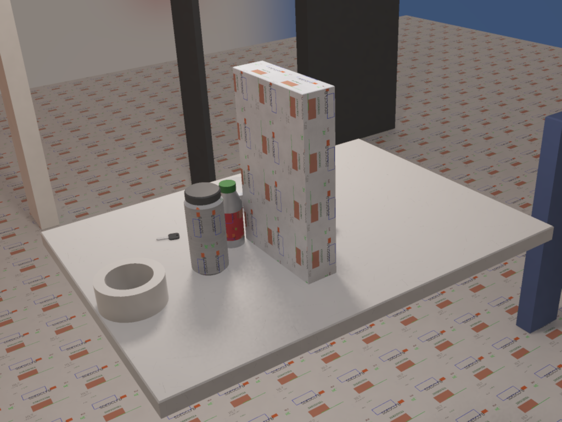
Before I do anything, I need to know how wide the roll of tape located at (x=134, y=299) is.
~10.6 centimetres
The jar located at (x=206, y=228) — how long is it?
~15.5 centimetres
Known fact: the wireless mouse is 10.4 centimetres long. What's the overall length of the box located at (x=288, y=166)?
~33.8 centimetres
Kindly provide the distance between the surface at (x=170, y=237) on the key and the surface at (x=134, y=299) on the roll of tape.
~25.6 centimetres
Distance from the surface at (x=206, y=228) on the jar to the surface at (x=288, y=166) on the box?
~16.9 centimetres
